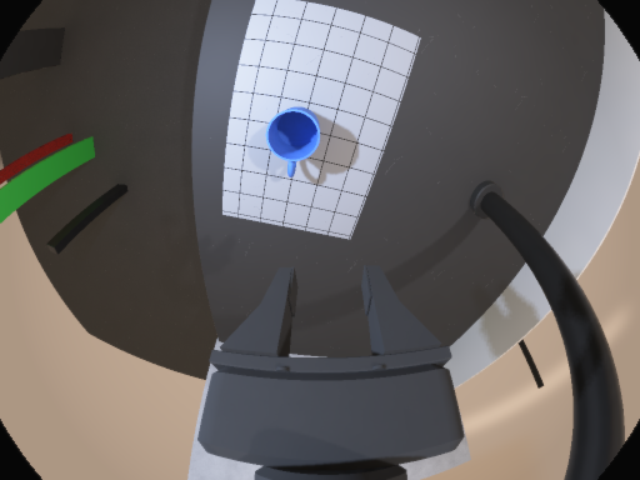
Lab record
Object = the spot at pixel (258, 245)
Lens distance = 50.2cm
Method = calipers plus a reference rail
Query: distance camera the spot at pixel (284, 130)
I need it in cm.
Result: 35.4cm
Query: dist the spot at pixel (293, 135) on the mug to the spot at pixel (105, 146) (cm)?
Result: 171.1cm
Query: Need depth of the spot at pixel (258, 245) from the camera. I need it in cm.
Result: 50.2cm
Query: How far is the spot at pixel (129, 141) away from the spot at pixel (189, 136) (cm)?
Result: 51cm
